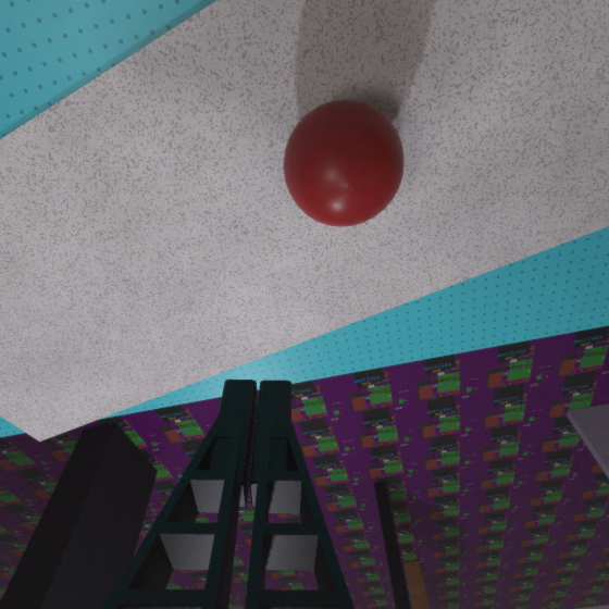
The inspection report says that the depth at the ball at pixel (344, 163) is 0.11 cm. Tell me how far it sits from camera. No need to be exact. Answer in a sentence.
That 0.11 cm doesn't fit this picture. I'd estimate 19 cm.
